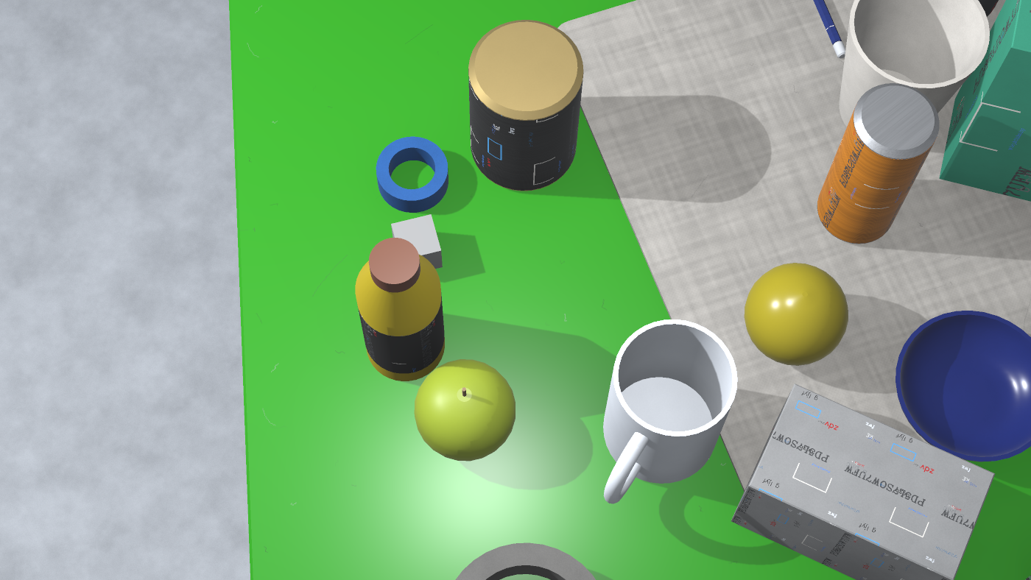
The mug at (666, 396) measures 72 millimetres across.
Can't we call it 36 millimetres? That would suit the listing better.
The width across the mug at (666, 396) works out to 72 millimetres.
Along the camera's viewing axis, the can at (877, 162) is 1027 millimetres out.
